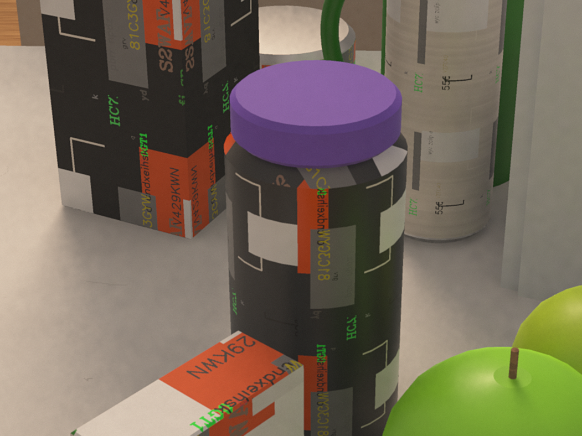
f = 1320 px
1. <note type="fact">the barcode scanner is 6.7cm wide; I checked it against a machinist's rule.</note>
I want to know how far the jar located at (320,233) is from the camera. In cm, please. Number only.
42.9
